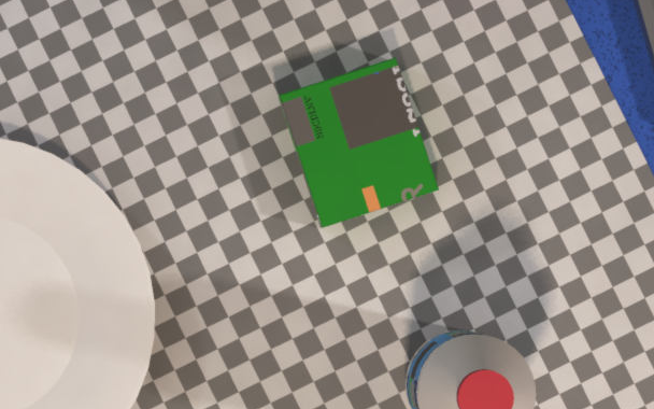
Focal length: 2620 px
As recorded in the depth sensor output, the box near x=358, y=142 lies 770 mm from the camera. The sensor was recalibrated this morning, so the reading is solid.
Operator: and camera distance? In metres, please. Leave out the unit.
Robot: 0.77
